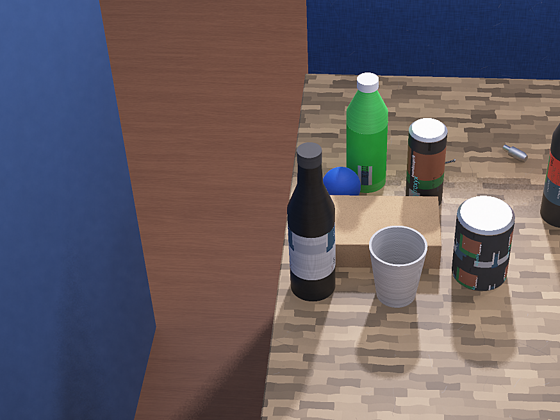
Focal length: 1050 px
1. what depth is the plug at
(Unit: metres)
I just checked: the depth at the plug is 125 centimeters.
1.25 m
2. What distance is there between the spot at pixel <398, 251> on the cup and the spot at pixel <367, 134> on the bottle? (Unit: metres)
0.15 m
